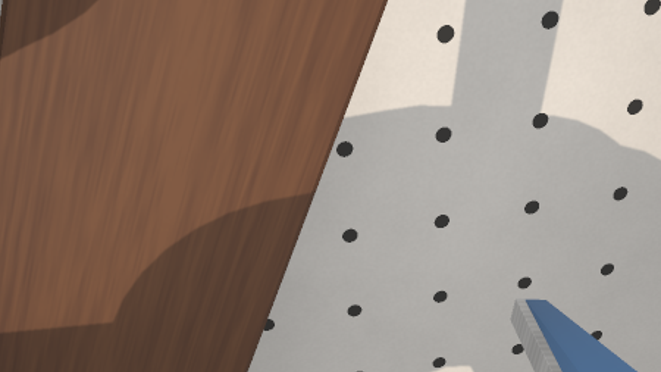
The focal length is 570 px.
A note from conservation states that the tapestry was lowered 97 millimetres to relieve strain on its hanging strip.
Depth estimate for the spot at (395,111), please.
roughly 107 millimetres

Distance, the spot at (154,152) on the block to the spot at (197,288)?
roughly 24 millimetres

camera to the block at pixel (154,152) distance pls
roughly 77 millimetres

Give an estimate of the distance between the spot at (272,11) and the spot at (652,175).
roughly 94 millimetres

